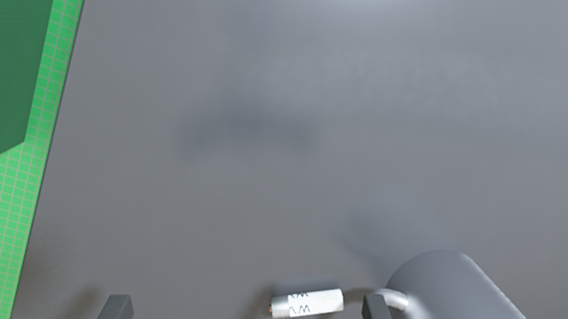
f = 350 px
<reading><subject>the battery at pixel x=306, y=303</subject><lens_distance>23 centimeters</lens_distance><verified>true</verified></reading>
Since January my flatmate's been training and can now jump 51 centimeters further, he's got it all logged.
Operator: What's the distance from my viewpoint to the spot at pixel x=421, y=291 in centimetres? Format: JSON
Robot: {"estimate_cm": 21.4}
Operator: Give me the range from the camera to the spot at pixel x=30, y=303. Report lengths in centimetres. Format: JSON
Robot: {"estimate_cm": 22.6}
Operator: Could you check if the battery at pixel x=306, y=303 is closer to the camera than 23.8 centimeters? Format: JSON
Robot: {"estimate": true}
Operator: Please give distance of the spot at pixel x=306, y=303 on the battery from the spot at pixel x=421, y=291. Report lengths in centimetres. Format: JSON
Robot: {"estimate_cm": 7.2}
